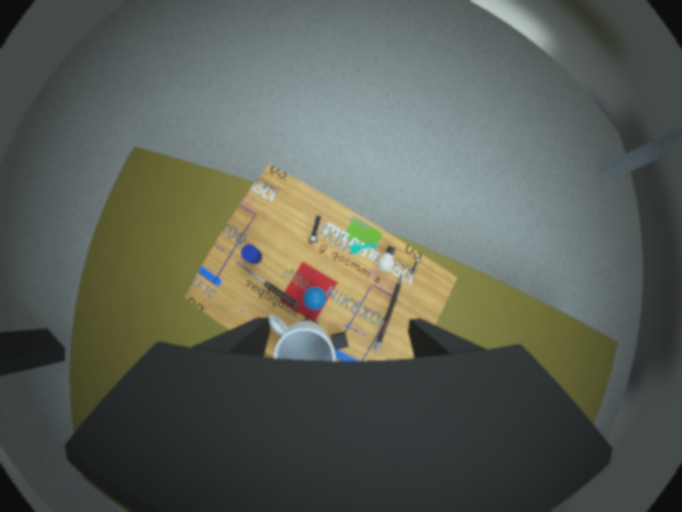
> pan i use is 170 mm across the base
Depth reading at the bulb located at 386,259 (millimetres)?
431 mm
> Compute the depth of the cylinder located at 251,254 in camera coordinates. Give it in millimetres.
380 mm
